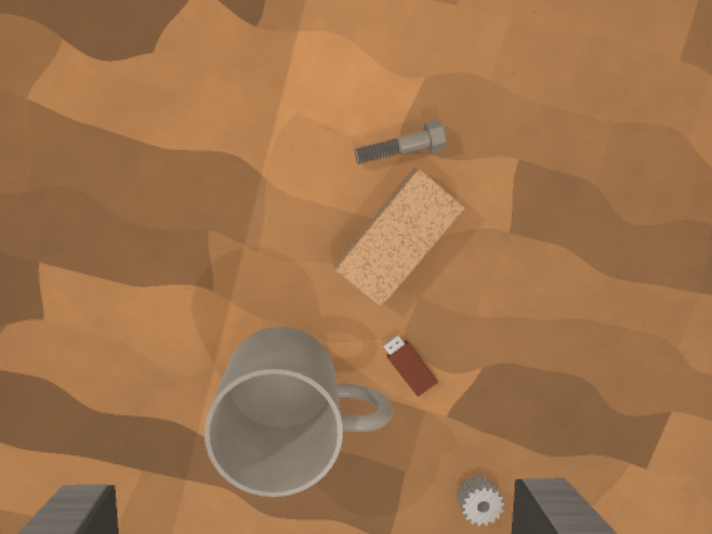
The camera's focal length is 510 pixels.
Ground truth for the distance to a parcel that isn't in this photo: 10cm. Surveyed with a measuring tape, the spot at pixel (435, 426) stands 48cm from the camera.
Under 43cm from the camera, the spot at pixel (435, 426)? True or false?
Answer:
False.
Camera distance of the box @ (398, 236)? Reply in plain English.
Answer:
42cm.
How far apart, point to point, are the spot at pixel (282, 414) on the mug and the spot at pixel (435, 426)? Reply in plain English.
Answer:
Straight line: 14cm.
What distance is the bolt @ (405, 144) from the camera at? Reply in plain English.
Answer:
It's 41cm away.
